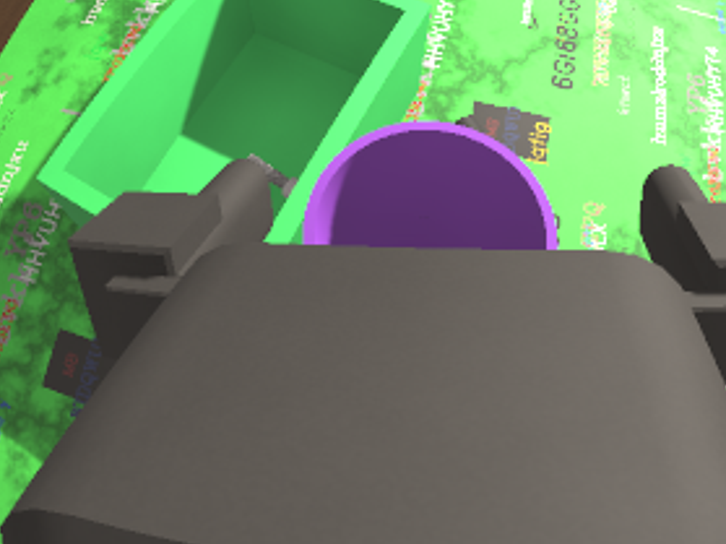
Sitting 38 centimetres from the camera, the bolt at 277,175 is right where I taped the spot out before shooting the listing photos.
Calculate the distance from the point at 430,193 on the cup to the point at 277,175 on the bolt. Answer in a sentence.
The vector from the point at 430,193 on the cup to the point at 277,175 on the bolt has a length of 12.4 centimetres.

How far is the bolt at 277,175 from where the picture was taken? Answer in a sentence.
The distance from the camera to the bolt at 277,175 is 38 centimetres.

